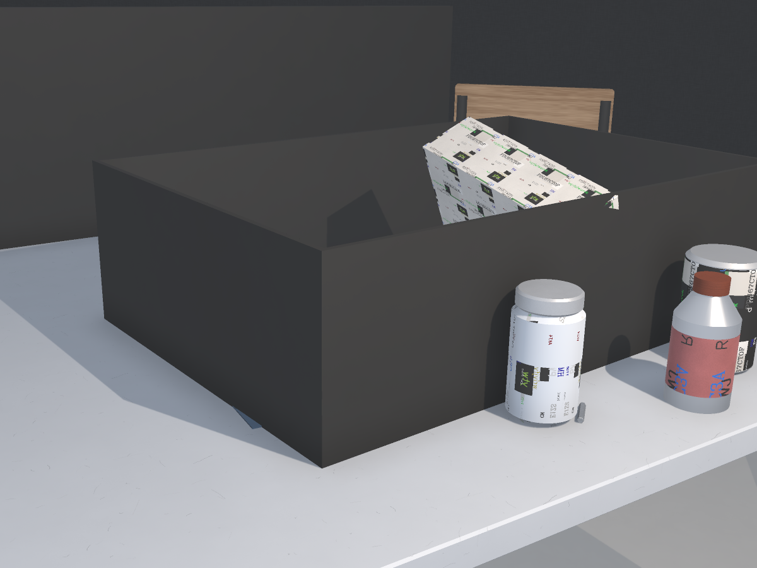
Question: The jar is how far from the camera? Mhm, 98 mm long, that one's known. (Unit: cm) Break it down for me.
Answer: Physical span = 9.8 cm (given)
Endpoints: (541, 426), (550, 279)
Apparent span = √((550 - 541)² + (426 - 279)²) = 147 px
Focal length ≈ 950 px
Depth = focal length × physical span / apparent span = 950 × 9.8 / 147 = 63.3 cm
